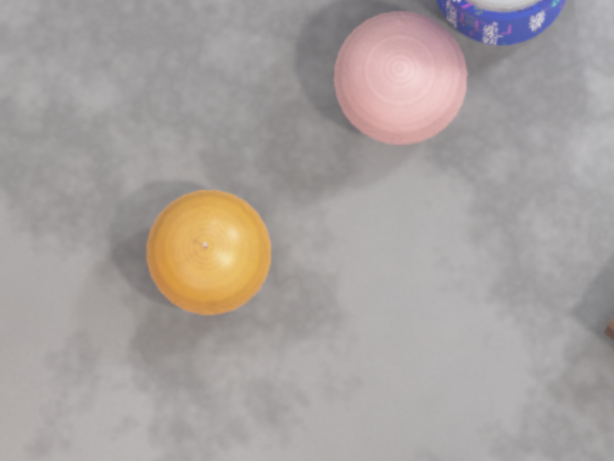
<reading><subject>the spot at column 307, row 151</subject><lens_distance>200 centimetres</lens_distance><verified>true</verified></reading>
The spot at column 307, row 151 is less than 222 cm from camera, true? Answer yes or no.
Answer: Yes
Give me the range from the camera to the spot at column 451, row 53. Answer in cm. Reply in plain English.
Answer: 196 cm from the camera.
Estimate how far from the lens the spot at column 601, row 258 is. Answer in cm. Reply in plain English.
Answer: 199 cm from the camera.
